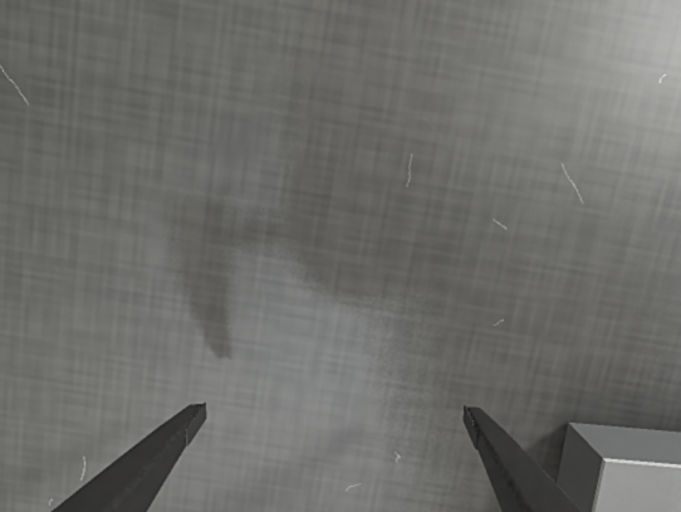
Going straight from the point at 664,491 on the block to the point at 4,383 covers 0.28 m.
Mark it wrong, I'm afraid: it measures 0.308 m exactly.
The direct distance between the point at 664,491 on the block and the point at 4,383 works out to 0.308 m.
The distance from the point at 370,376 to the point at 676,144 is 0.176 m.
